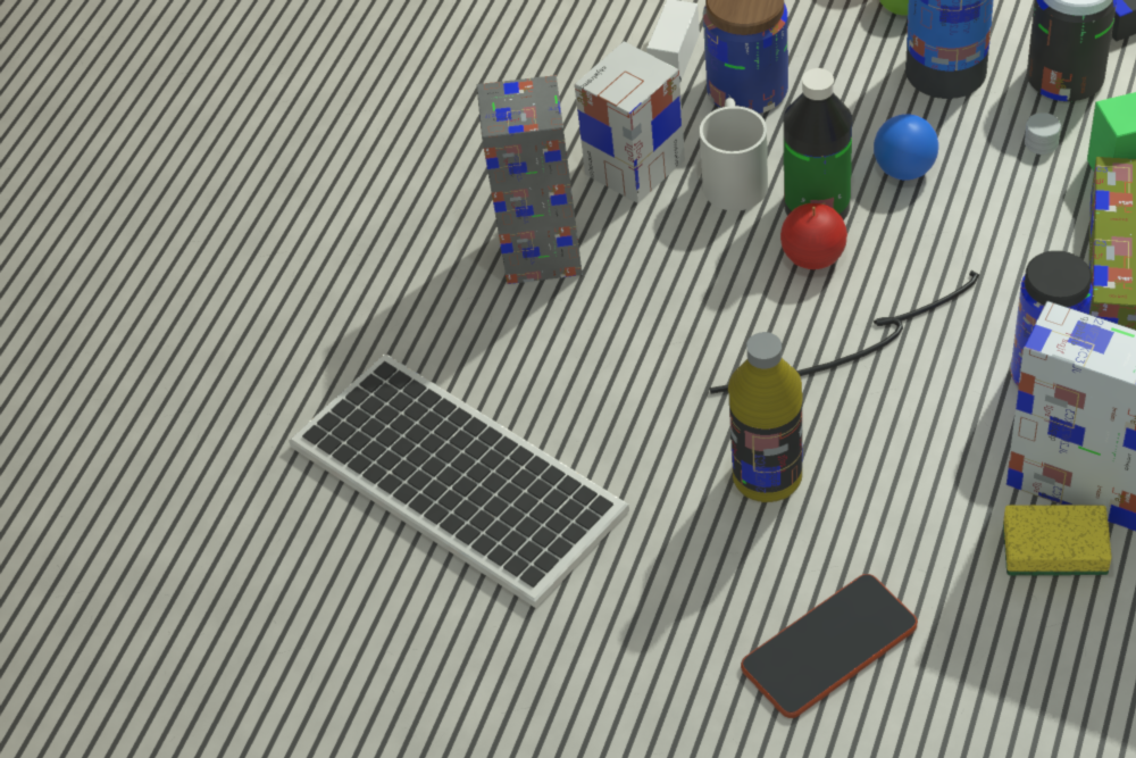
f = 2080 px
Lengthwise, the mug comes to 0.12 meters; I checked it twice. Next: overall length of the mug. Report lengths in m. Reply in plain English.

The span of the mug along its longest direction is 0.12 meters.

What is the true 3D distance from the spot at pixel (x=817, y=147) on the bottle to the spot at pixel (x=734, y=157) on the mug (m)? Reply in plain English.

Measured in 3D, the distance from the spot at pixel (x=817, y=147) on the bottle to the spot at pixel (x=734, y=157) on the mug is 0.1 meters.

